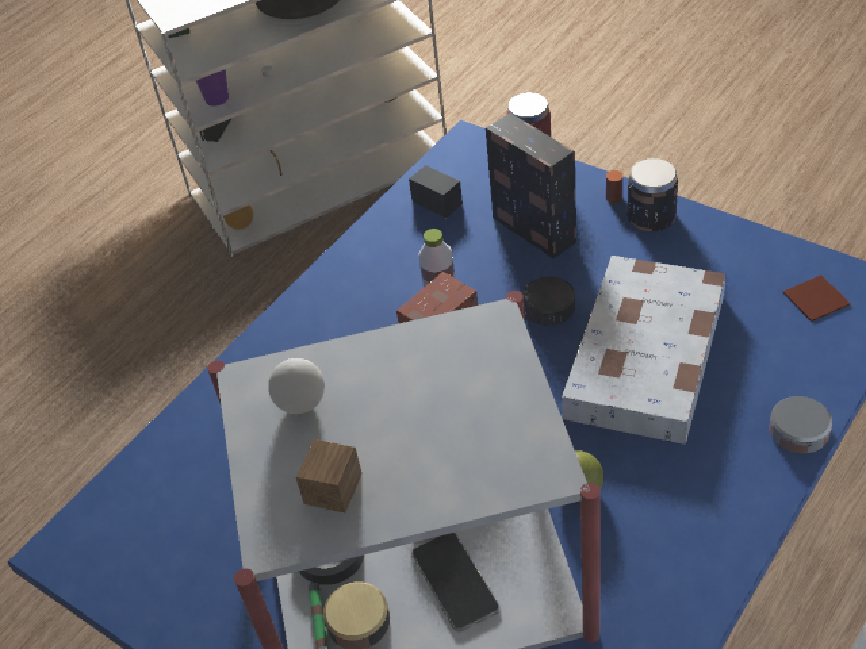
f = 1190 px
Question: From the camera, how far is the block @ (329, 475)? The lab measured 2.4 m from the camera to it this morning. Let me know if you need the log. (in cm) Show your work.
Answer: Distance from the camera ≈ 240.0 cm (from the question)
Answer: 240.0 cm
